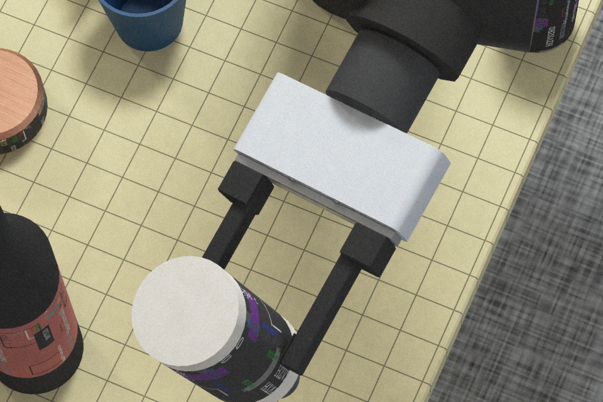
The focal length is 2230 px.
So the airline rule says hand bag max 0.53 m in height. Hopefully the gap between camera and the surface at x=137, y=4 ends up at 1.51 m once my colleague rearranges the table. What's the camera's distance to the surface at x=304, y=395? 1.74 m
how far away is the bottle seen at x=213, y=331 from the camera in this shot 1.31 m
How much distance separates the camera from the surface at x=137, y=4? 1.88 m
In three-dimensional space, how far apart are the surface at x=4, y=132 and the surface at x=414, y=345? 0.37 m
